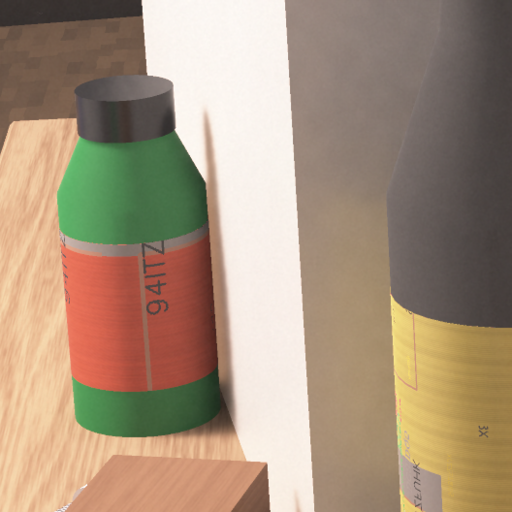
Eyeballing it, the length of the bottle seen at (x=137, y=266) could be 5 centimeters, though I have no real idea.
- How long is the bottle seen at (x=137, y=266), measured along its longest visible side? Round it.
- 11 centimeters
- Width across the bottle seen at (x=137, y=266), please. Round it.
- 4 centimeters
